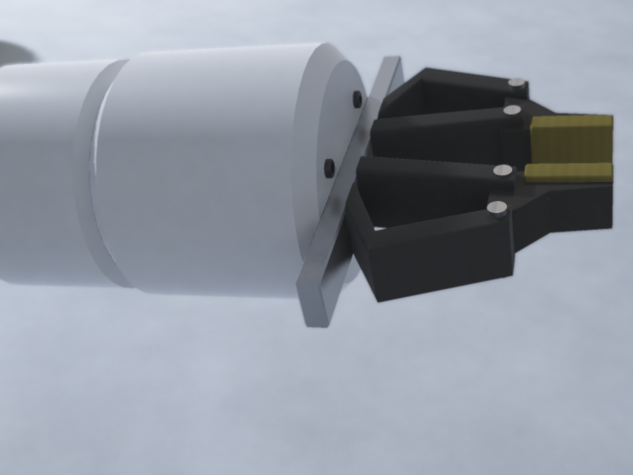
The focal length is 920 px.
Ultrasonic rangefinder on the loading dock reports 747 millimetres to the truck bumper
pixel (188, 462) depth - 388 millimetres.
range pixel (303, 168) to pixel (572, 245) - 342 millimetres.
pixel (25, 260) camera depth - 258 millimetres.
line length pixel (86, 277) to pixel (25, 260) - 17 millimetres.
